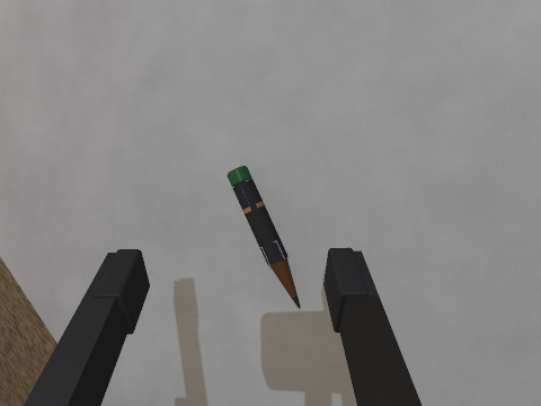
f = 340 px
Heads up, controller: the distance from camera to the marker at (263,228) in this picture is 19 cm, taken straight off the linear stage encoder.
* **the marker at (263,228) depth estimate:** 19 cm.
